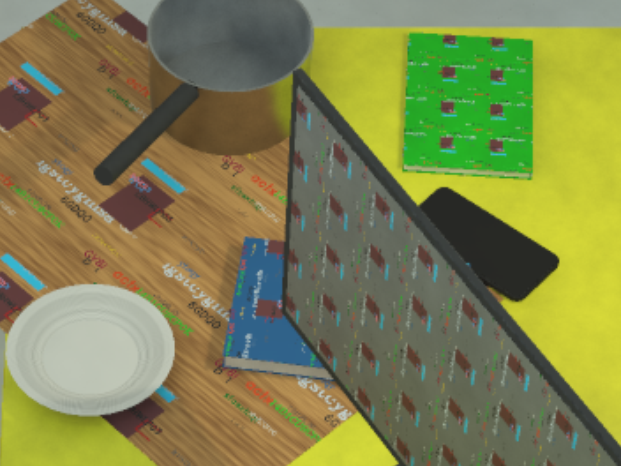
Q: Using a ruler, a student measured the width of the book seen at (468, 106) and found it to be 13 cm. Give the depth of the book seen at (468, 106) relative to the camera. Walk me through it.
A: Actual size ≈ 13.0 cm (as stated)
Endpoints: (407, 103), (532, 108)
Size in pixels = √((532 - 407)² + (108 - 103)²) = 125 px
Focal length ≈ 2600 px
Depth = focal length × actual size / size in pixels = 2600 × 13.0 / 125 = 270.4 cm
